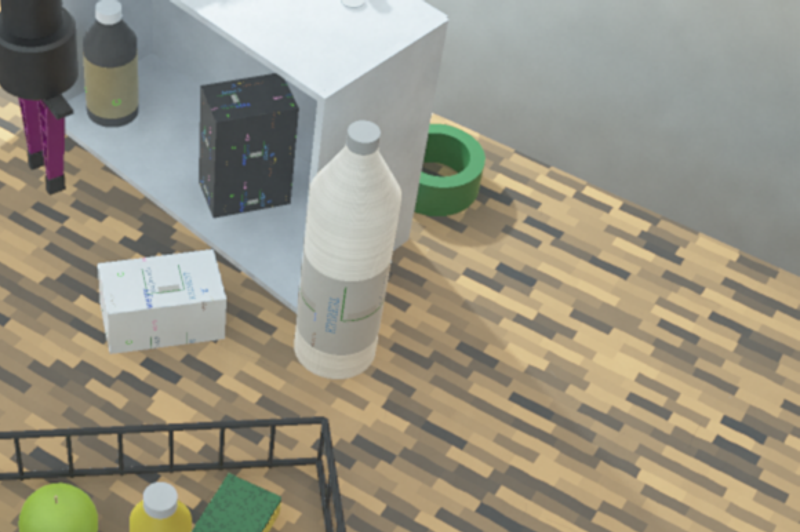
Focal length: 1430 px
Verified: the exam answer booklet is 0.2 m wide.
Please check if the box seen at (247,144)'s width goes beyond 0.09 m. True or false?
true
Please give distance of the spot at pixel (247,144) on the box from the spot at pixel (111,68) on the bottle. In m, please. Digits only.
0.21
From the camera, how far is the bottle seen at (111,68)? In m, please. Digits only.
1.69
